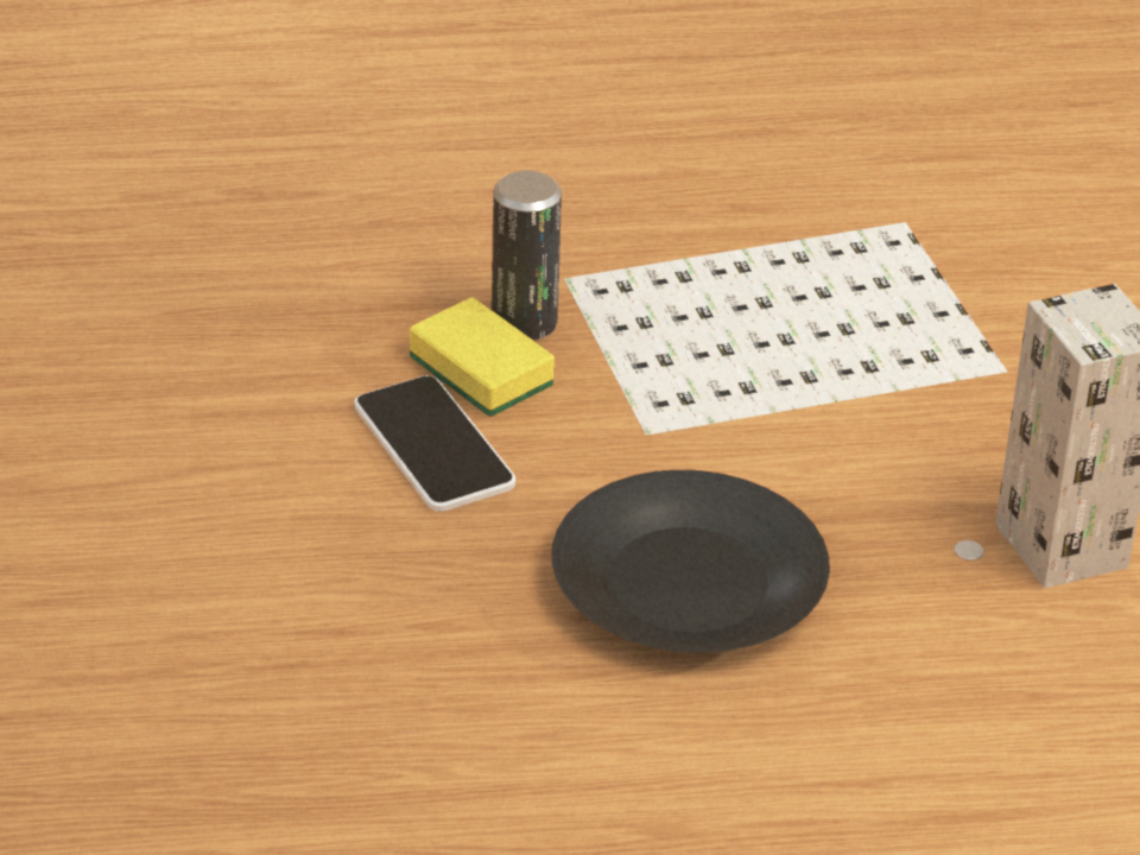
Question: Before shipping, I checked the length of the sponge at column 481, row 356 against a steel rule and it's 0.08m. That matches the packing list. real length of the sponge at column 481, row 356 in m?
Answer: 0.08m.

